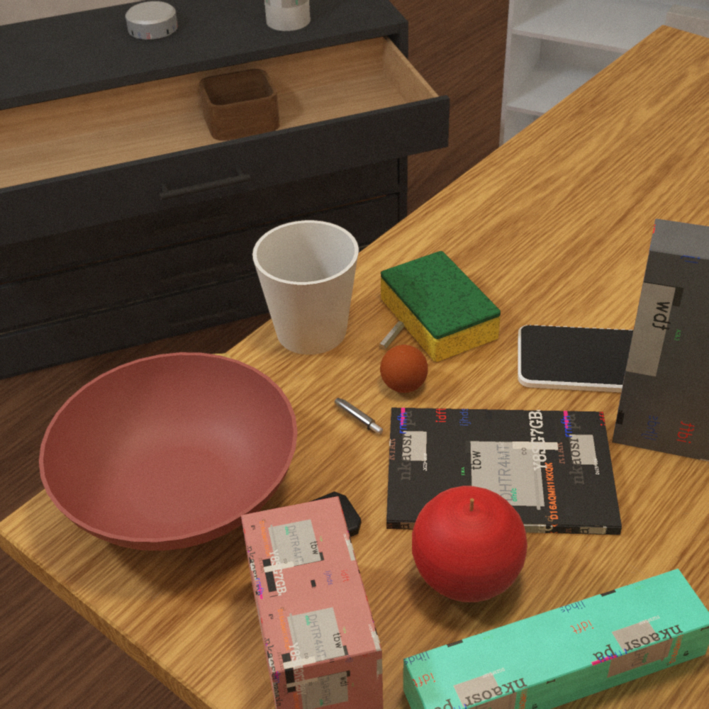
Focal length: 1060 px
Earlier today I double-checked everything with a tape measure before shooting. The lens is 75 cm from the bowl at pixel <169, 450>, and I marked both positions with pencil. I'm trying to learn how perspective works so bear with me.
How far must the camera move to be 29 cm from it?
46 cm.
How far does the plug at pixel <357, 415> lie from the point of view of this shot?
76.4 cm.
